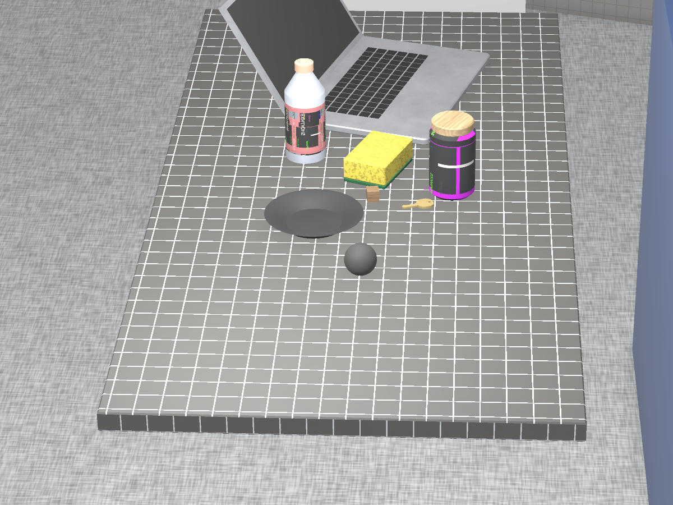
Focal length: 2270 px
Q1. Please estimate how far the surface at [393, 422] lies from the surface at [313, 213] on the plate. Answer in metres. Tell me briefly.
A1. About 0.57 m apart.

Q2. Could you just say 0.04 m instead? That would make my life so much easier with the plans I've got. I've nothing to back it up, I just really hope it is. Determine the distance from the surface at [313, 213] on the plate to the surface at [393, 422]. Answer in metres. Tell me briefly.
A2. I'd say 0.57 m.

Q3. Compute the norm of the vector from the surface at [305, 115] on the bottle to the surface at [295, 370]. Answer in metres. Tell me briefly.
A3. Somewhere around 0.62 m.

